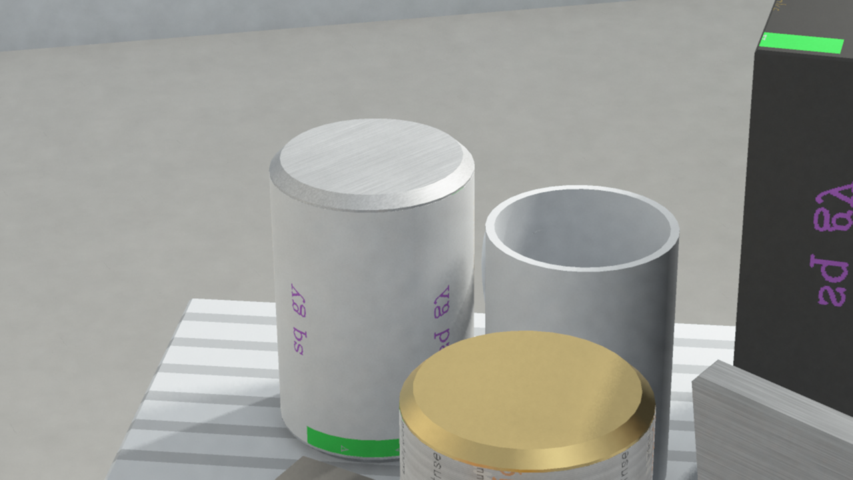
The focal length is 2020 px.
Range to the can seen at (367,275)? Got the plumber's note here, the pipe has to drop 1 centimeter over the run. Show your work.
Real size ≈ 12.7 cm
Edges: (371, 119), (371, 462)
Size in the image = 462 - 119 = 343 px
Distance from the camera = focal length * real size / size in the image = 2020 * 12.7 / 343 = 74.8 cm
